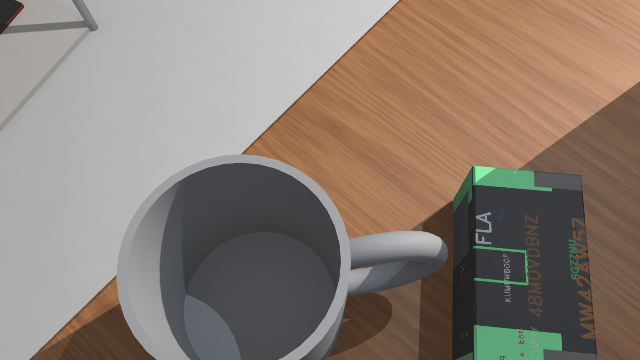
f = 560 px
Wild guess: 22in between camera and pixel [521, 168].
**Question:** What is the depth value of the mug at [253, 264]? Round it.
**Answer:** The depth is 9in.

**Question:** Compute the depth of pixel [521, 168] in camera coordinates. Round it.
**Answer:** I'd say 10in.

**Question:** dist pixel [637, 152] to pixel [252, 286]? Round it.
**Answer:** Approximately 7in.

